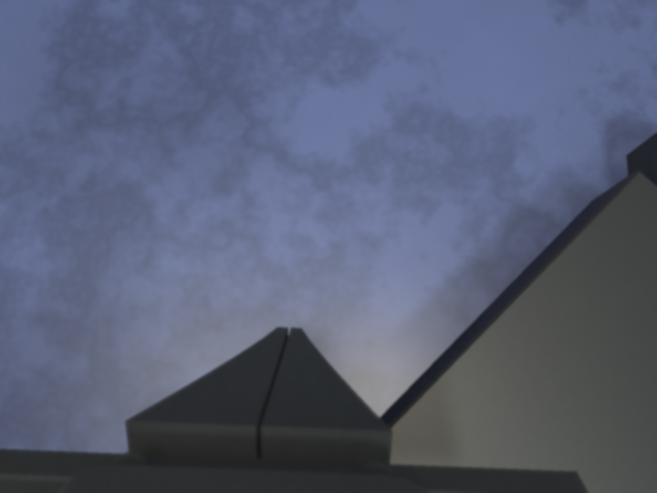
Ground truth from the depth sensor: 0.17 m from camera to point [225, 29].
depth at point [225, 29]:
0.17 m
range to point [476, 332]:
0.13 m
